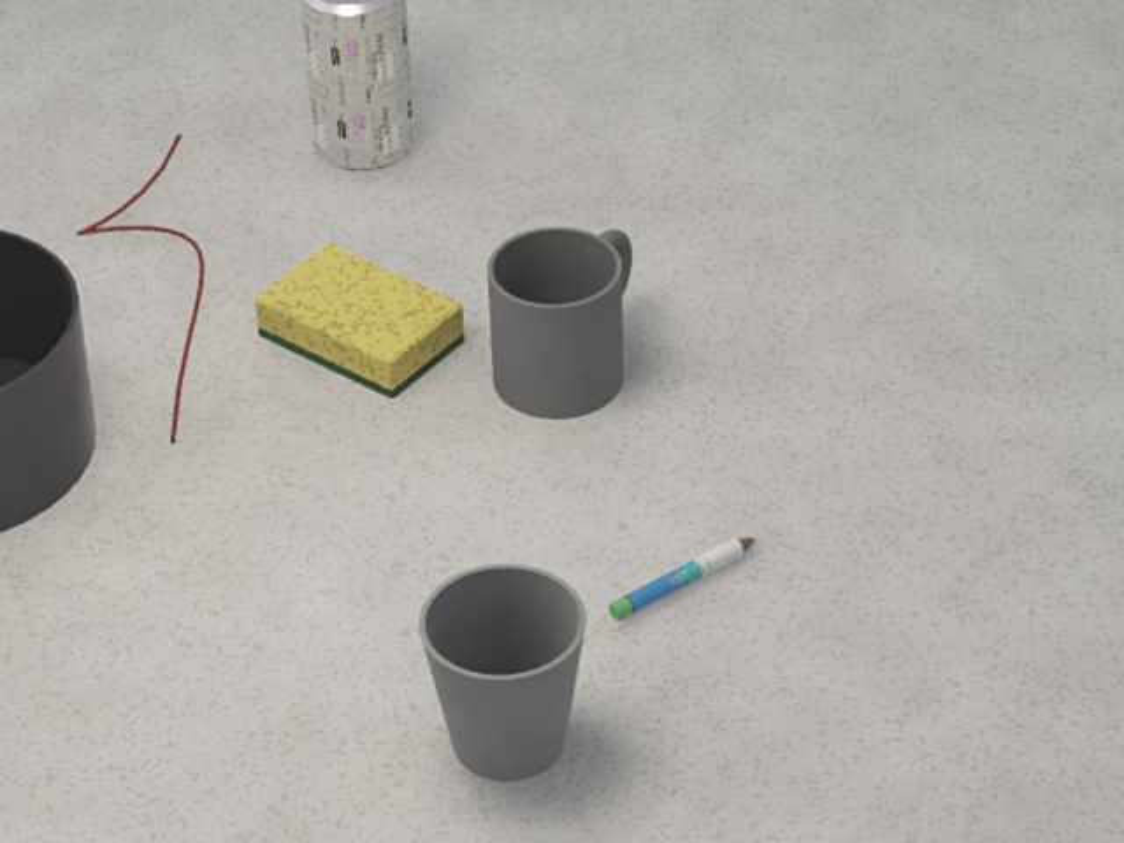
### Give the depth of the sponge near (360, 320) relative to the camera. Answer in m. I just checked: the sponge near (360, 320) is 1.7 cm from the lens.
That 1.7 cm doesn't fit this picture. I'd estimate 1.71 m.

